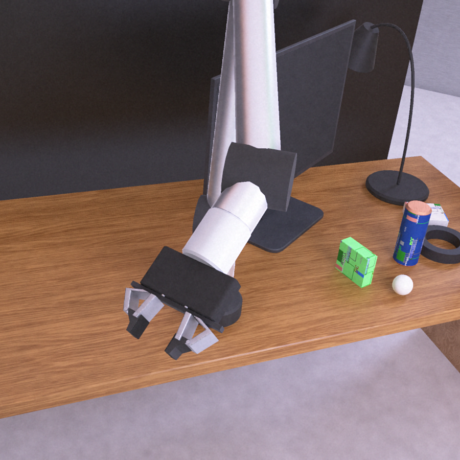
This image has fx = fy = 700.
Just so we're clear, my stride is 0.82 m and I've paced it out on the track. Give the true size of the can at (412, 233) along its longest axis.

0.14 m

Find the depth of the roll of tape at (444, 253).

1.47 m

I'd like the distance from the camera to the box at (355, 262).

1.37 m

